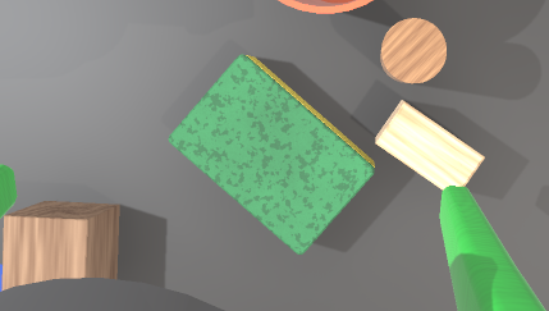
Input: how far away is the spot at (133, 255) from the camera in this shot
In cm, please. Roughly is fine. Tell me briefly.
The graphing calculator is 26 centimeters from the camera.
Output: The scene depth at the spot at (133, 255) is 42 centimeters.
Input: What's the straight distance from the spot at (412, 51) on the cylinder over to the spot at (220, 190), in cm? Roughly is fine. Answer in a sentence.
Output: The segment joining the spot at (412, 51) on the cylinder and the spot at (220, 190) has a length of 15 centimeters.
